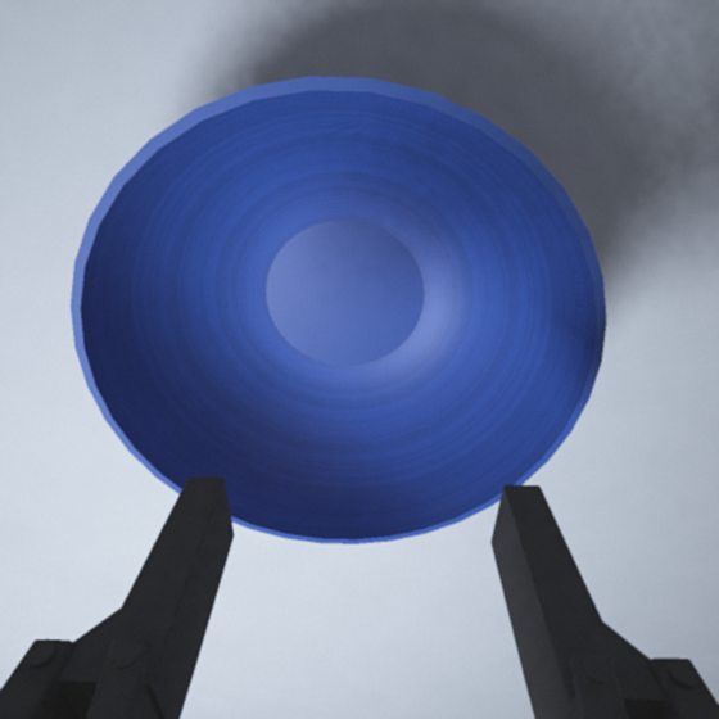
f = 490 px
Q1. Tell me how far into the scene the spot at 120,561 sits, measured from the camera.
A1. Roughly 32.1 cm

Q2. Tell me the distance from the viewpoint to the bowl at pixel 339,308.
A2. Roughly 22.2 cm

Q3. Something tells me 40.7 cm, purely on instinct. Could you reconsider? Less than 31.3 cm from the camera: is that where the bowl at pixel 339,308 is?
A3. Yes

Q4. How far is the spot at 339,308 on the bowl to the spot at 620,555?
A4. Roughly 24.7 cm

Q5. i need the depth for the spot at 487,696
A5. Roughly 40.7 cm

